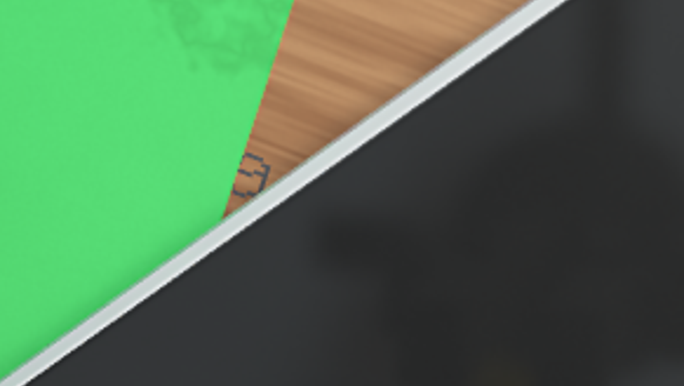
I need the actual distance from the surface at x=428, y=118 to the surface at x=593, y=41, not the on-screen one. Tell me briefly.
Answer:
Approximately 2.4 centimeters.
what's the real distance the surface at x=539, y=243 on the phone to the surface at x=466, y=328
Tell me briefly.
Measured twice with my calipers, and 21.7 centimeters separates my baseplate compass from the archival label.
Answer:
roughly 1.6 centimeters
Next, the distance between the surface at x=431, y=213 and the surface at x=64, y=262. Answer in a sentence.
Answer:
That's roughly 5.8 centimeters.
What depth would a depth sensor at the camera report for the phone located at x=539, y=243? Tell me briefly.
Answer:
Approximately 15.8 centimeters.
